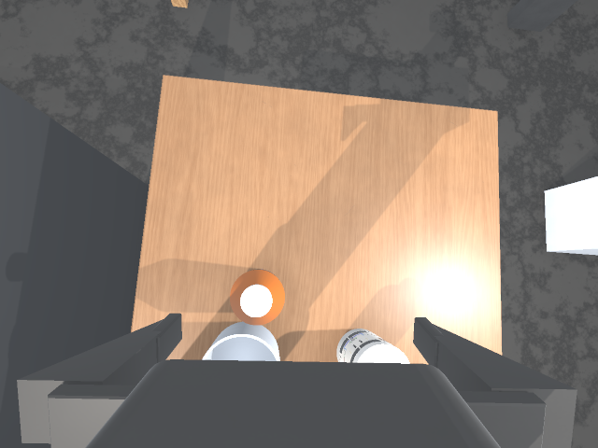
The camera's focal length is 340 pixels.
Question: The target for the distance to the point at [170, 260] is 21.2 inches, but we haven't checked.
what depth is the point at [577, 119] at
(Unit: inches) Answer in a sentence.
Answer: It's 57.9 inches away.

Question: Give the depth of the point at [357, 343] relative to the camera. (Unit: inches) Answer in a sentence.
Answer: I'd say 15.8 inches.

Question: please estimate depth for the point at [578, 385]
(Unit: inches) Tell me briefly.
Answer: 51.9 inches from the camera.

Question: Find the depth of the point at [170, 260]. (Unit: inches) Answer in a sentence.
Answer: It's about 17.7 inches away.

